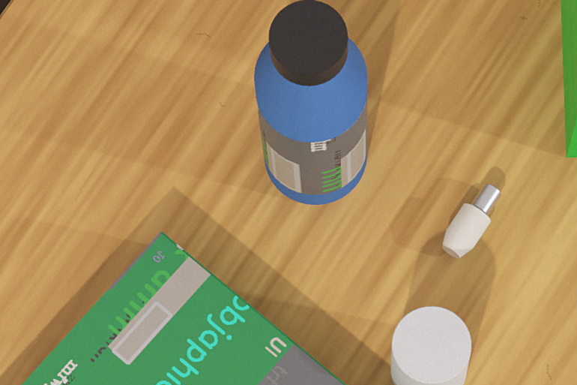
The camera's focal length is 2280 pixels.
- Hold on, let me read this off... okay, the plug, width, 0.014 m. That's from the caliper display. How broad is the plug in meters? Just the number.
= 0.014
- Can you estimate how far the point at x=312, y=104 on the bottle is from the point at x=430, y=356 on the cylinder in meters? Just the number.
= 0.12
